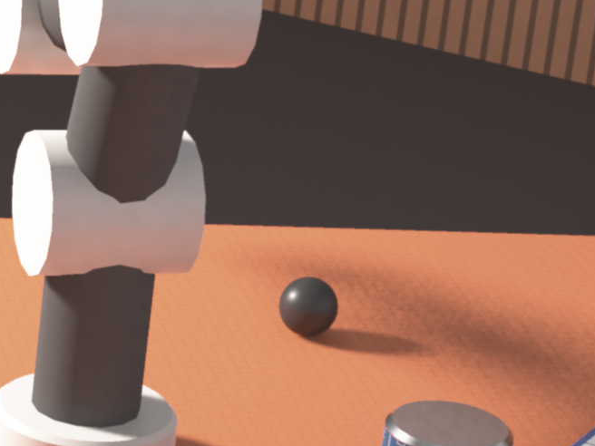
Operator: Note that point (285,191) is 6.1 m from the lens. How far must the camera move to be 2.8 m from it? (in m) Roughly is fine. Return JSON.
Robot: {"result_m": 3.3}
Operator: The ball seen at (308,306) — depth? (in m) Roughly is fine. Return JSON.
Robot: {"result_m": 2.9}
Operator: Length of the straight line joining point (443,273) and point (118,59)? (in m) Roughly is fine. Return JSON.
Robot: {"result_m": 0.8}
